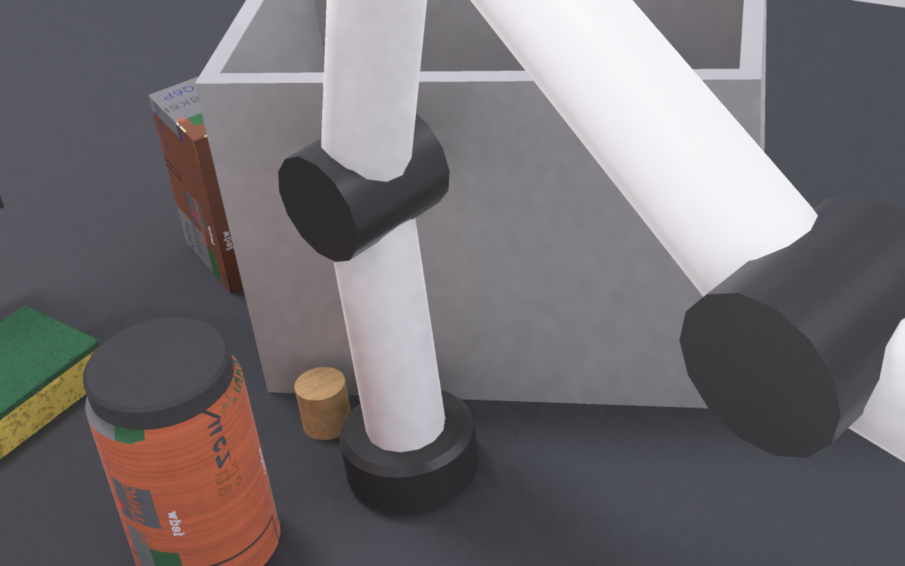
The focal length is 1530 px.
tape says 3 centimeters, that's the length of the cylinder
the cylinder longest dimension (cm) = 3
